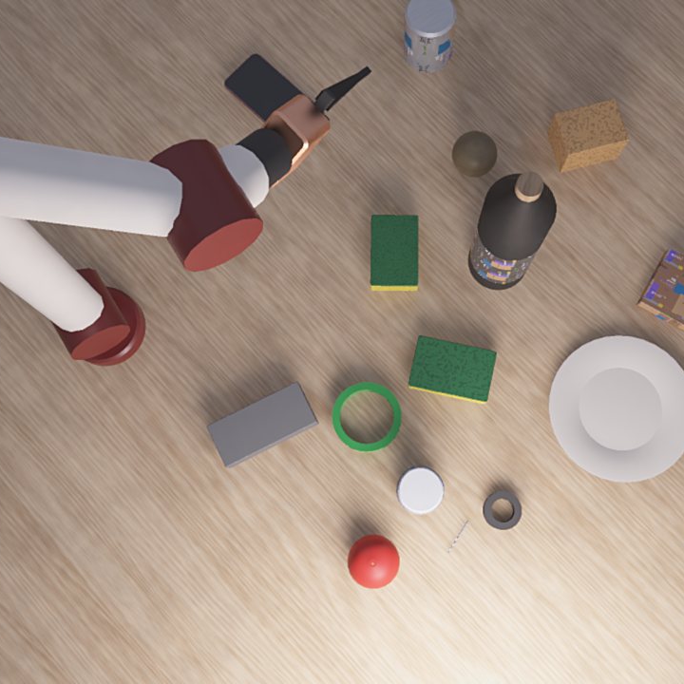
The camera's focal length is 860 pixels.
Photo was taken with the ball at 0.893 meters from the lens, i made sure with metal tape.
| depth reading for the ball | 0.893 meters. |
